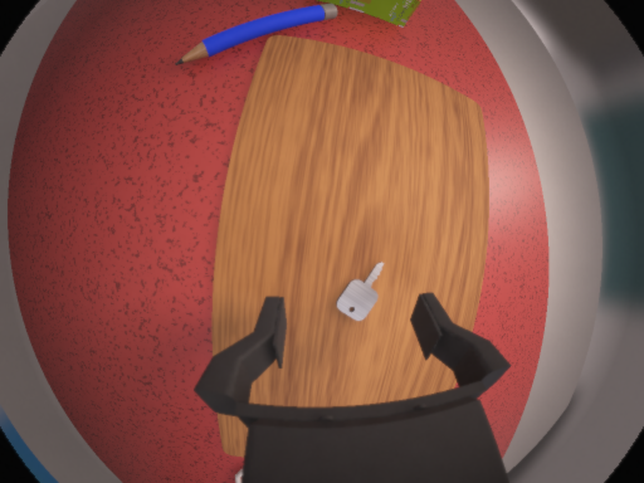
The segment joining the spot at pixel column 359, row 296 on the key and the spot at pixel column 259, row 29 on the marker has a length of 215 millimetres.
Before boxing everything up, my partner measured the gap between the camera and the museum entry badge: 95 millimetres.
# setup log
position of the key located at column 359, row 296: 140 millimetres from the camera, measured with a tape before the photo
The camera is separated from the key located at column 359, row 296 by 140 millimetres.
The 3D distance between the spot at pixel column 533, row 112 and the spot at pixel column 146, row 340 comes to 2332 millimetres.
